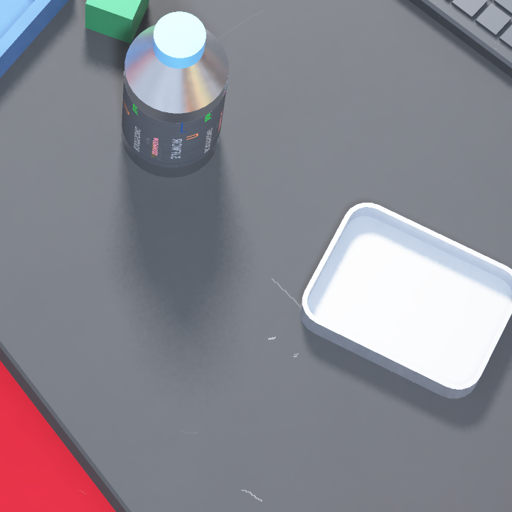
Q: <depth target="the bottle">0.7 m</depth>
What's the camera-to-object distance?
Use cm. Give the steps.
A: Distance from the camera = 70.0 cm (your figure)
No estimate is needed, so the answer is 70.0 cm.
